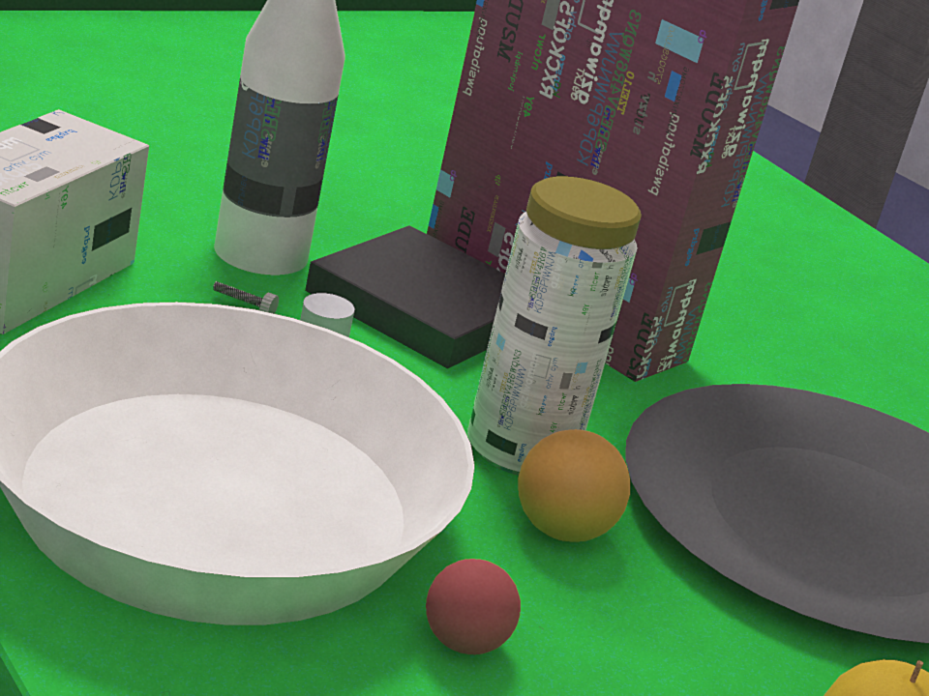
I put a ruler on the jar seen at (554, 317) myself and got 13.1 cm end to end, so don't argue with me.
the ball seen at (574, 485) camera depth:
69.3 cm
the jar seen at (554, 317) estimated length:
13.1 cm
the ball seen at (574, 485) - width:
4.5 cm
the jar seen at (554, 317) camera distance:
71.7 cm
